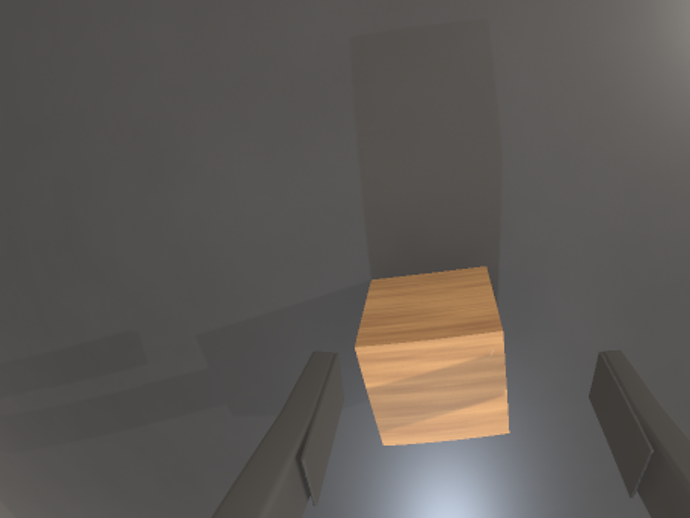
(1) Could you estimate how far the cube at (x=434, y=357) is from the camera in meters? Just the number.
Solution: 0.141
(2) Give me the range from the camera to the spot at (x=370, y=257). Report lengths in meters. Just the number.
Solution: 0.183
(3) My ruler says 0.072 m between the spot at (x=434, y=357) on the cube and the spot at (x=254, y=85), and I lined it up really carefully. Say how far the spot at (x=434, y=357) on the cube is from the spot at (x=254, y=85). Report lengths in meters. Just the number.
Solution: 0.072
